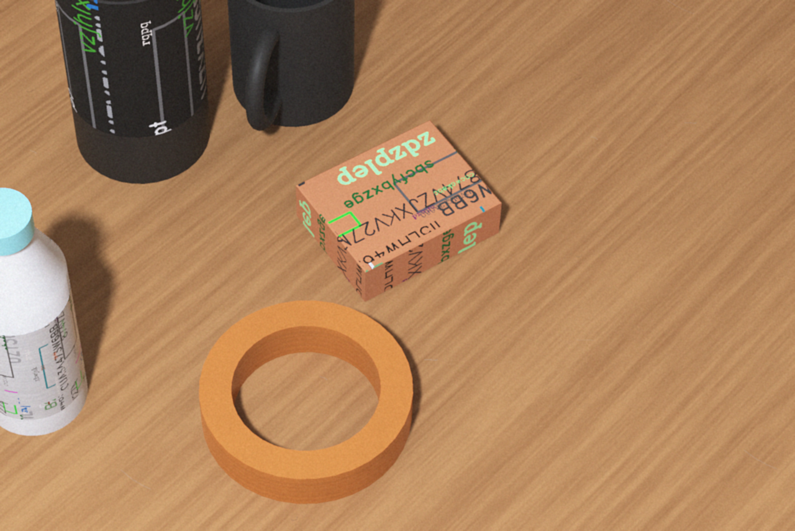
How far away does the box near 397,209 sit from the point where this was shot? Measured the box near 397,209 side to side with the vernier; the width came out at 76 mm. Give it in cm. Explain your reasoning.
True span = 7.6 cm (from the question)
Edge pixels: (322, 247), (472, 170)
Apparent span = √((472 − 322)² + (247 − 170)²) = 169 px
Focal length ≈ 2130 px
Depth = focal length × true span / apparent span = 2130 × 7.6 / 169 = 95.8 cm
